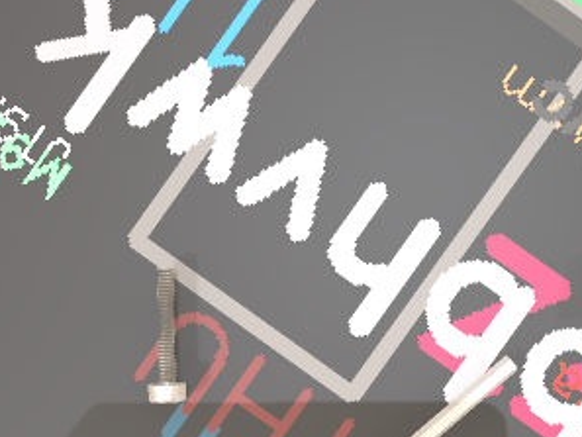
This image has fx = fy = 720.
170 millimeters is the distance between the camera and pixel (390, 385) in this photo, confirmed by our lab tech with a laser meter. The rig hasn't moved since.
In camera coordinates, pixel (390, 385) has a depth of 170 millimeters.
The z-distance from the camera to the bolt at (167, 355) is 172 millimeters.
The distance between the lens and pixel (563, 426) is 164 millimeters.
